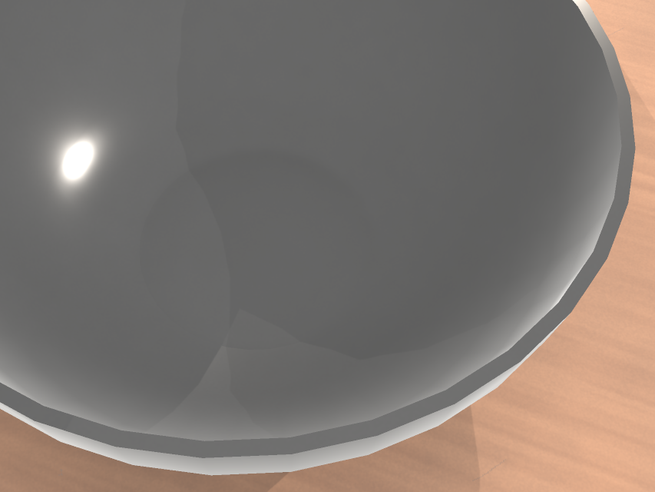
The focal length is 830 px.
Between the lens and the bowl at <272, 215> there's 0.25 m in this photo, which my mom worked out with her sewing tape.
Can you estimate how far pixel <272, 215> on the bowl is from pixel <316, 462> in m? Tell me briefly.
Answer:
Straight line: 0.11 m.
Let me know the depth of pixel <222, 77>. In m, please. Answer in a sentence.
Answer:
That's 0.265 m.
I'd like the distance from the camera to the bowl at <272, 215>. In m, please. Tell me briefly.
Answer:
Depth: 0.25 m.
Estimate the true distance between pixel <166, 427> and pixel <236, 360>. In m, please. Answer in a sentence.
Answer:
It comes to 0.036 m.
